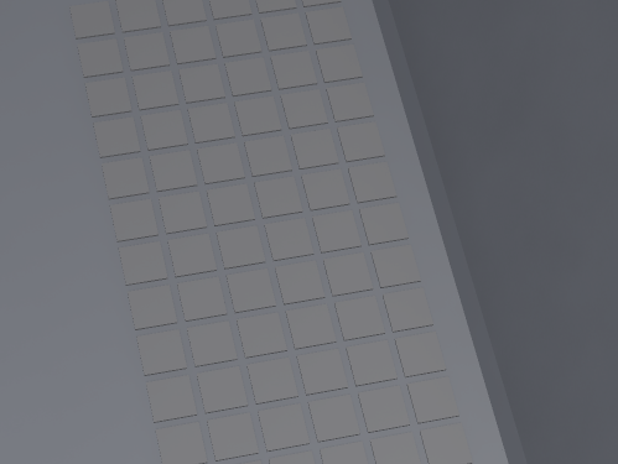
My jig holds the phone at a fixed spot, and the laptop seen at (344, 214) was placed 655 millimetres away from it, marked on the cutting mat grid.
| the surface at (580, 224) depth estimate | 599 millimetres |
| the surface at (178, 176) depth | 657 millimetres |
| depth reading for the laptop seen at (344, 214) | 655 millimetres |
